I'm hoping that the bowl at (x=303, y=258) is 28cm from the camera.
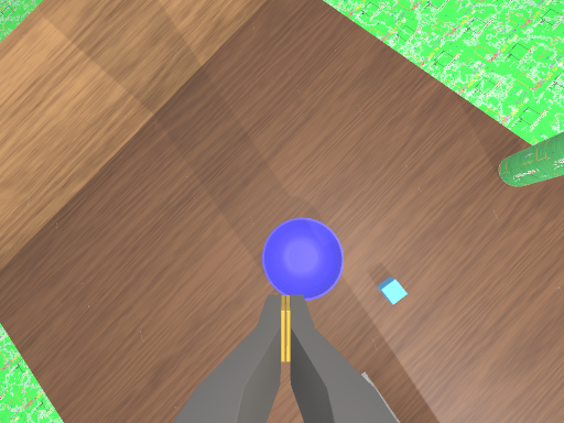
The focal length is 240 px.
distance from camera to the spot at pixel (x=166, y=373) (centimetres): 41.5
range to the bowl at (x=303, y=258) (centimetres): 41
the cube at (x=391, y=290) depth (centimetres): 36.4
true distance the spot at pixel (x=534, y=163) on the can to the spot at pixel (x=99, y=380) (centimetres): 77.9
